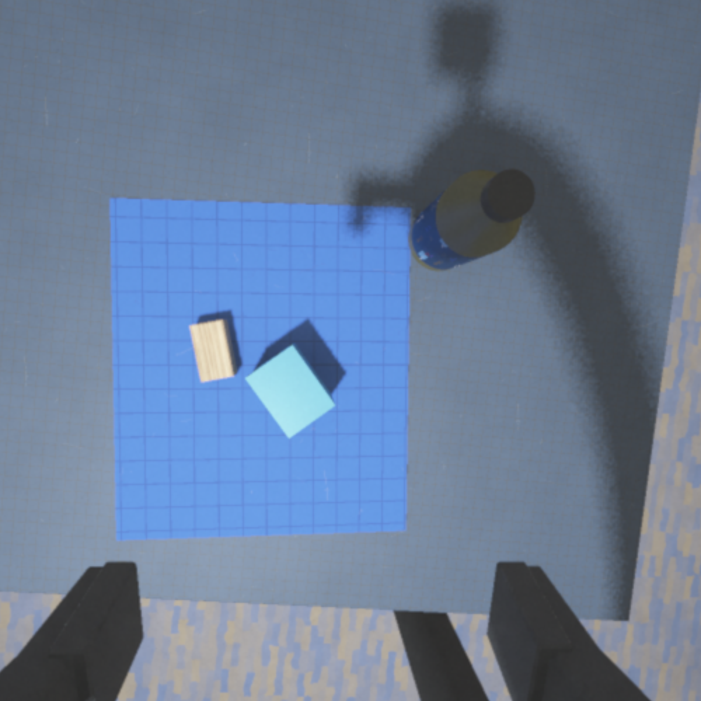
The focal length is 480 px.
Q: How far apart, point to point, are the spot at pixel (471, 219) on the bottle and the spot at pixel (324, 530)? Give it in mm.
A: Straight line: 313 mm.
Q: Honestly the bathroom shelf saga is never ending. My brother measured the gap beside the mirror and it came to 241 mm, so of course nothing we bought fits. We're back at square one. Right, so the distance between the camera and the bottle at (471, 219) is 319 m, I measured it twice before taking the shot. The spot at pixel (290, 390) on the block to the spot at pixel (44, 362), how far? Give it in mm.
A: Roughly 229 mm in a straight line.
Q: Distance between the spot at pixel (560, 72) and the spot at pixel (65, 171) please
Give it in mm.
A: Approximately 465 mm.
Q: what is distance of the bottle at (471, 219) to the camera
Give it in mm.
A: I think there's been a mix-up: it looks like 319 mm, not 319 m.
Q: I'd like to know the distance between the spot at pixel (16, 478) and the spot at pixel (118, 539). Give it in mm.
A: Roughly 105 mm.
